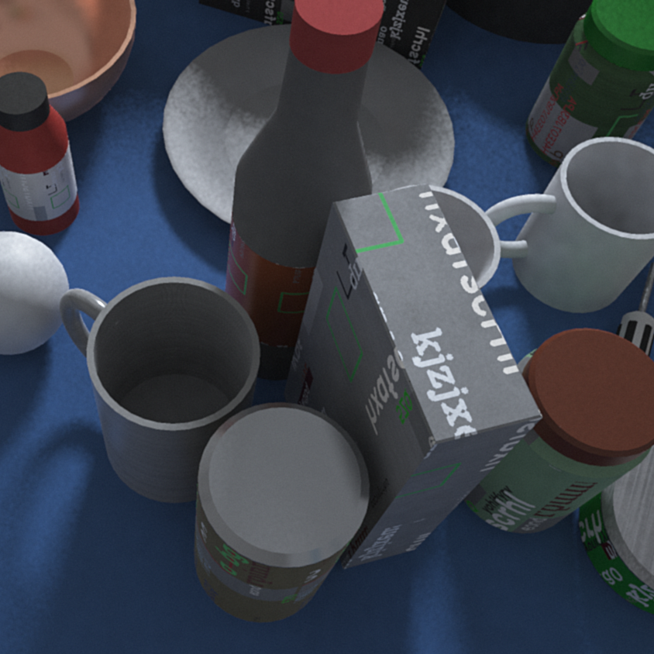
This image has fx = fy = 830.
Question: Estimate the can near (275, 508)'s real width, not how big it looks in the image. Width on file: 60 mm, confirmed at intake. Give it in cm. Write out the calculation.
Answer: Actual span ≈ 6.0 cm (your figure)
Answer: 6.0 cm
